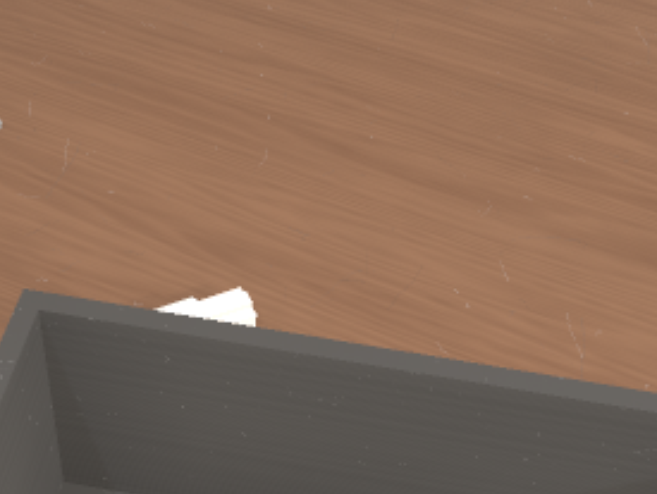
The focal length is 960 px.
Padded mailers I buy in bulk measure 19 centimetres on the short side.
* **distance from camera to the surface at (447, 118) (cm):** 37.8
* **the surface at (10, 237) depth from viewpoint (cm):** 31
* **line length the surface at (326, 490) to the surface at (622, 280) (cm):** 14.2
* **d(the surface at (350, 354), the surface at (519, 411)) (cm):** 3.8
